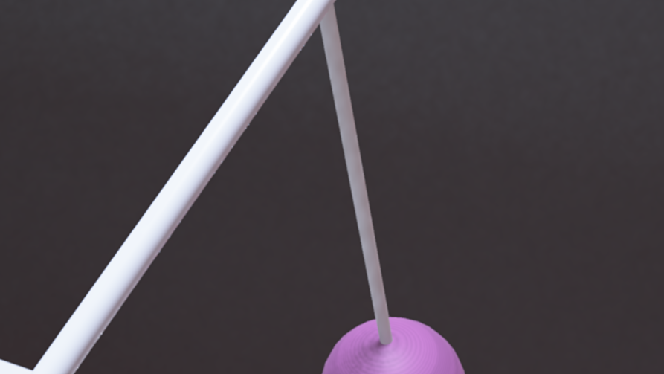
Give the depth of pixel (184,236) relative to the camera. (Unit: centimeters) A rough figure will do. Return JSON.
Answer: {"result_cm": 90}
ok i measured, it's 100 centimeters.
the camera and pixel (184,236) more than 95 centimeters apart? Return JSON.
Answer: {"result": true}
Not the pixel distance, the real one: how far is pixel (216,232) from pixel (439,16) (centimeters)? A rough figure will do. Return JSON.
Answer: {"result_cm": 38}
